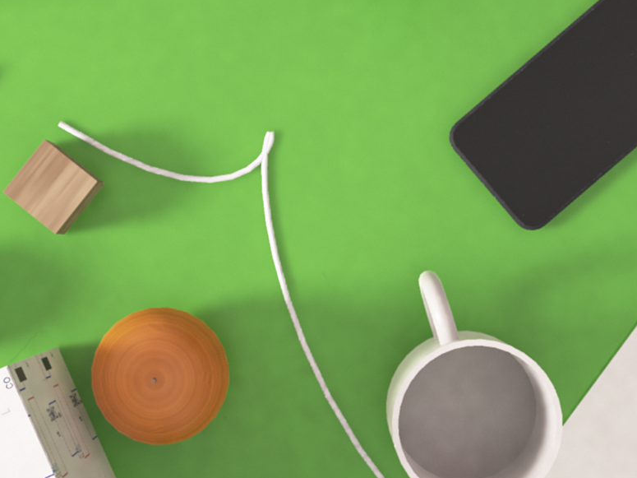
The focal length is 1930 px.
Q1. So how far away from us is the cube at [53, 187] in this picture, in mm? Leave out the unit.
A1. 1017

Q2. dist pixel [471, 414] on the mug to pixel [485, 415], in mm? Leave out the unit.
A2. 8

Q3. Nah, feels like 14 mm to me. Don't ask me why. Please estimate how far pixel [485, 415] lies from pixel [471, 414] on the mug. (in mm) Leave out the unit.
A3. 8

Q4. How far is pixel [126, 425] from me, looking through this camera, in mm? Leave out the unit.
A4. 997

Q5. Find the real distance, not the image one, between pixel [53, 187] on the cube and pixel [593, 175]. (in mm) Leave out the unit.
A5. 290

